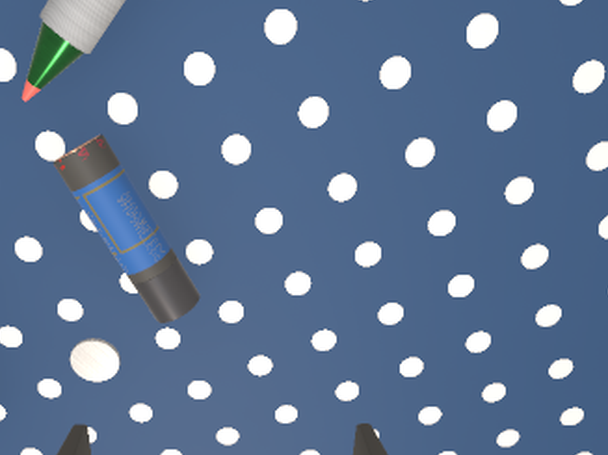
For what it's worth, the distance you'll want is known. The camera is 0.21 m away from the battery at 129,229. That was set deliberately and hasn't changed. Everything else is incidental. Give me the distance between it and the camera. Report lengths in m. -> 0.21
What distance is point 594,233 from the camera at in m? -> 0.278
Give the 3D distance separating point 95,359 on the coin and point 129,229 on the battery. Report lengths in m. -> 0.091
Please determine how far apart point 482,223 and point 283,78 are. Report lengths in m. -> 0.123
